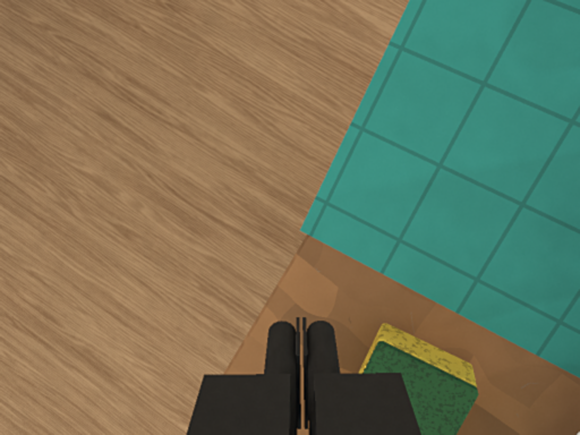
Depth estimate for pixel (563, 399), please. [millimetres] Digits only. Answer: 265
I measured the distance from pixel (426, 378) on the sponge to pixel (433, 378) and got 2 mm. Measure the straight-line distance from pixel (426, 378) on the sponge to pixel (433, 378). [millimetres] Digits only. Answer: 2
